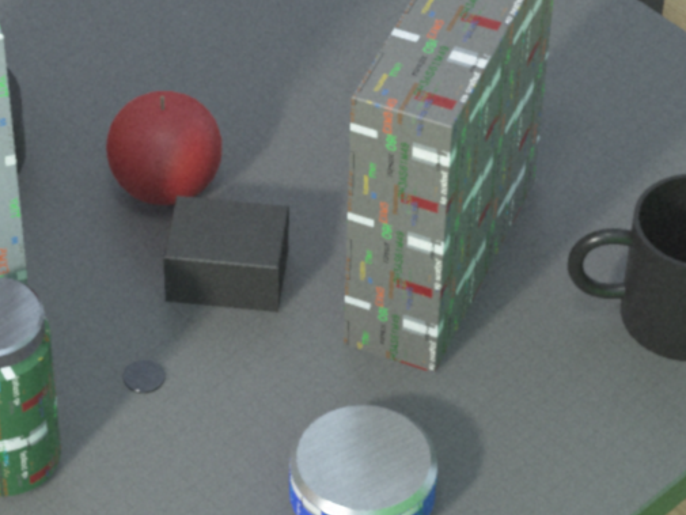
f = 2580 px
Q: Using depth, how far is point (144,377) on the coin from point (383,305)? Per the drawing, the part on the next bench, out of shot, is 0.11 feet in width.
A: I'd say 0.5 feet.
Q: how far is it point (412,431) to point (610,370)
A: Somewhere around 0.5 feet.
